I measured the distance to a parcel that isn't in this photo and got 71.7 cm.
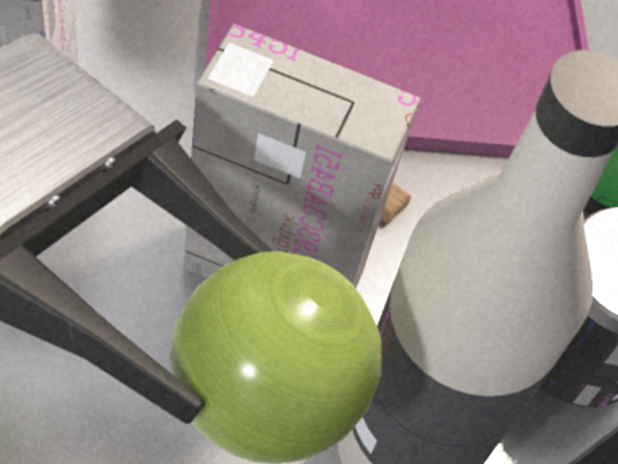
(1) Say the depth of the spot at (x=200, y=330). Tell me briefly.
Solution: Estimated at 39.4 cm.
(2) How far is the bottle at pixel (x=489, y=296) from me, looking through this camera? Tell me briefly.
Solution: 40.9 cm.
